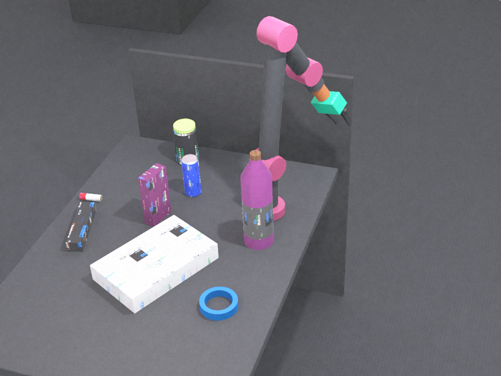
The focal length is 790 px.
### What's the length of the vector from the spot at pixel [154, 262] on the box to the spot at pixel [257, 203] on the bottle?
approx. 0.33 m

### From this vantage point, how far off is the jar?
approx. 2.6 m

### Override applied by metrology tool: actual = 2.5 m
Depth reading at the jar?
2.5 m

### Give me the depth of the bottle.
approx. 2.13 m

